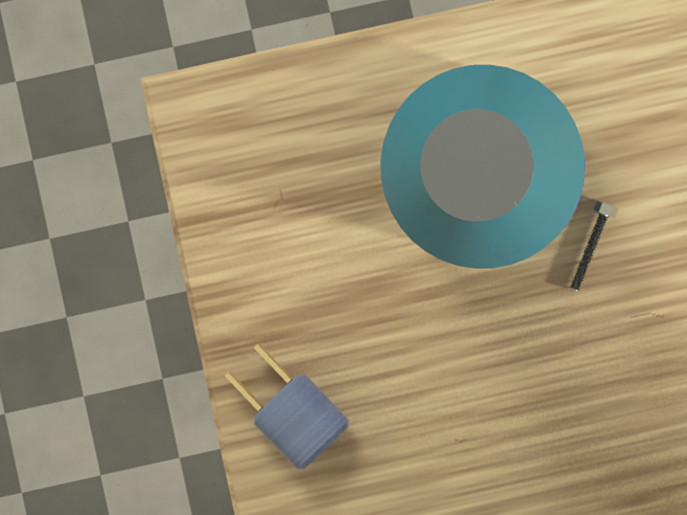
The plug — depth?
951 mm.
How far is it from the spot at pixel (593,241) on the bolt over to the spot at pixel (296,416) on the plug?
Approximately 108 mm.
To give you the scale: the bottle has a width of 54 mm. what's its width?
No need to estimate: it's 54 mm.
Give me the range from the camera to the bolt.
It's 910 mm away.
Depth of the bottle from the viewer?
The depth is 766 mm.
